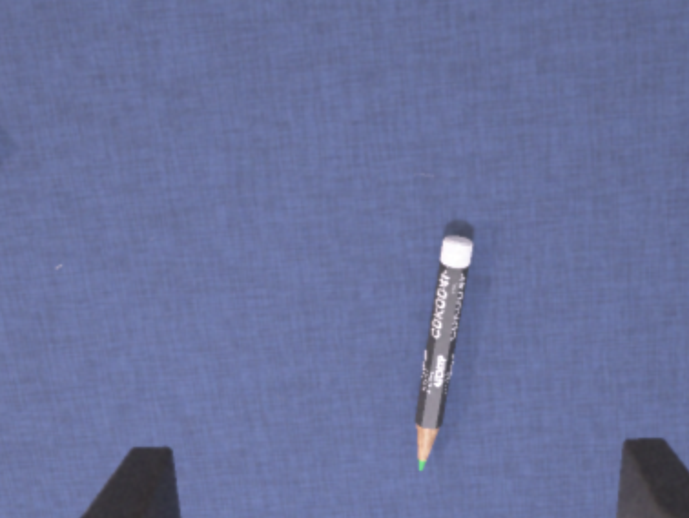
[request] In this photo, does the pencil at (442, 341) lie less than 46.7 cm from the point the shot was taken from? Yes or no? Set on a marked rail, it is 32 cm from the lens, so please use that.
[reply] Yes
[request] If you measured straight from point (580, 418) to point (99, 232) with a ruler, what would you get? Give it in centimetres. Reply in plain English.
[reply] It comes to 20 cm.
